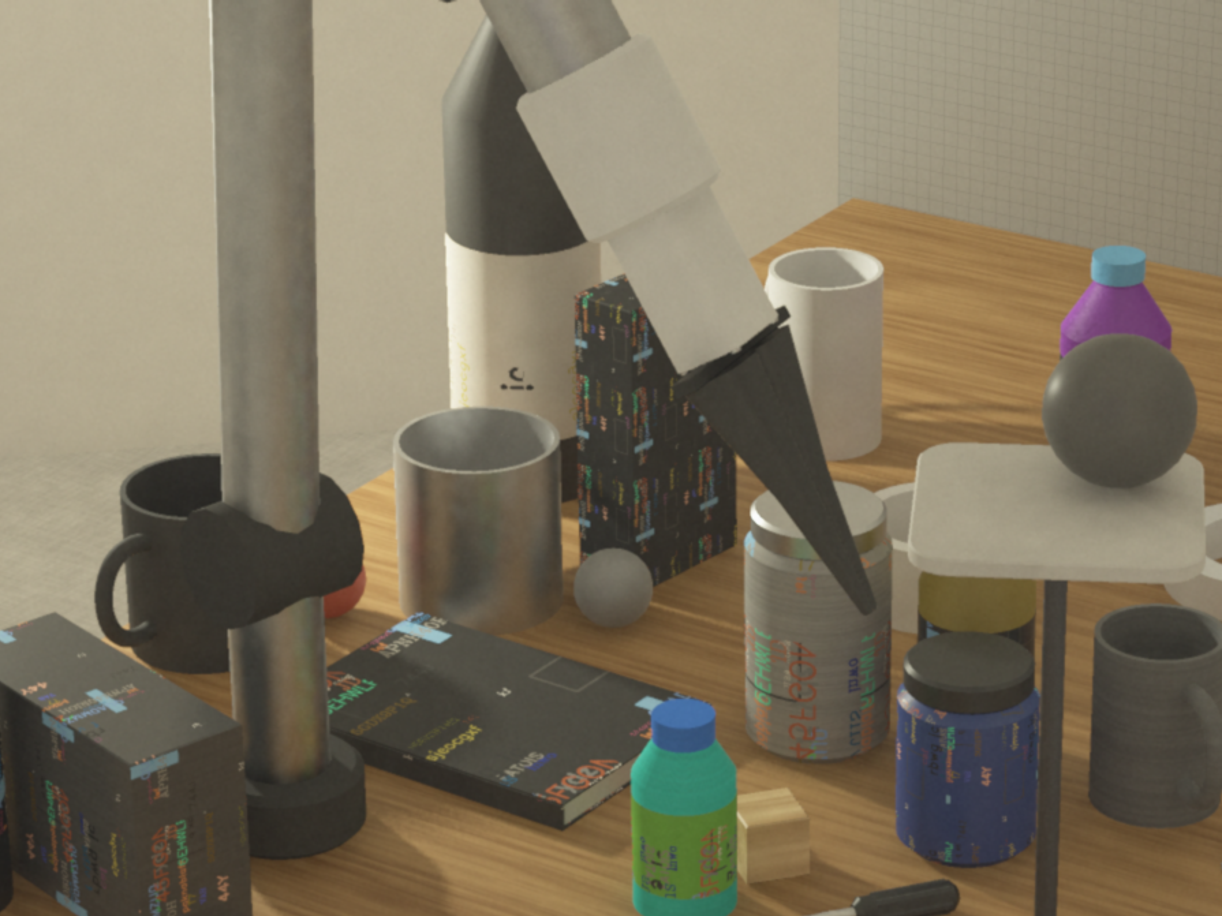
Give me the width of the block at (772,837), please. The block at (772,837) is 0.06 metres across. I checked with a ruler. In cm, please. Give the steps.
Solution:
True span = 6.0 cm (given)
Answer: 6.0 cm
